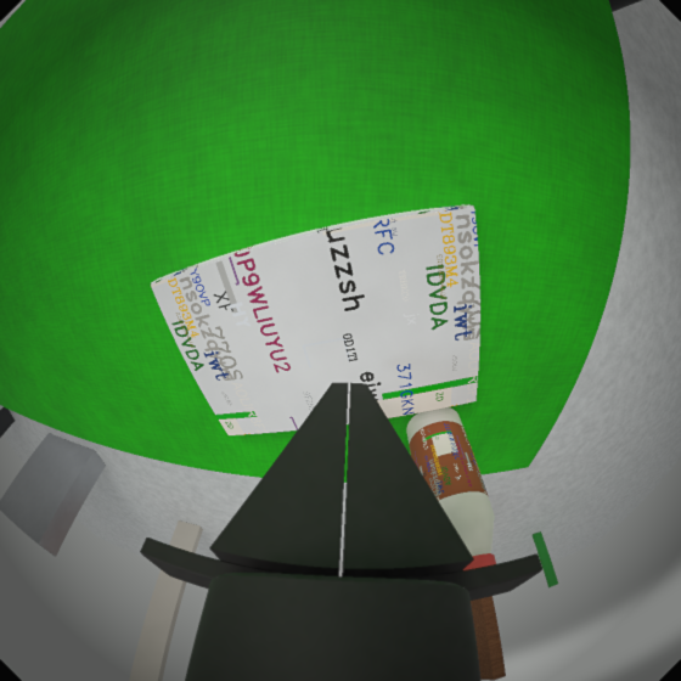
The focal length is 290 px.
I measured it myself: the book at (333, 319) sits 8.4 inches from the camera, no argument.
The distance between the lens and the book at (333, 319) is 8.4 inches.
